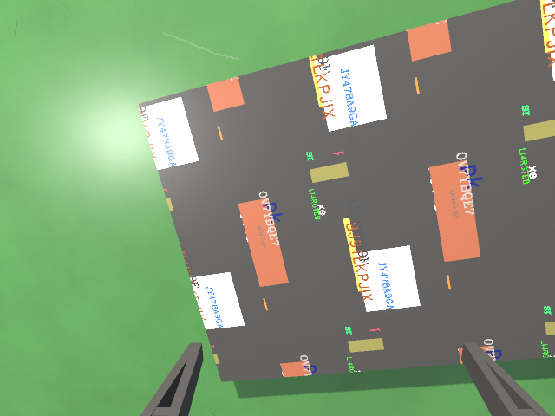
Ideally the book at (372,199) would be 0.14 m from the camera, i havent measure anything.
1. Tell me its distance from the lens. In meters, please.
0.206
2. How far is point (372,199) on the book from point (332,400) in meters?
0.136
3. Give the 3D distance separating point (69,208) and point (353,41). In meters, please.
0.194
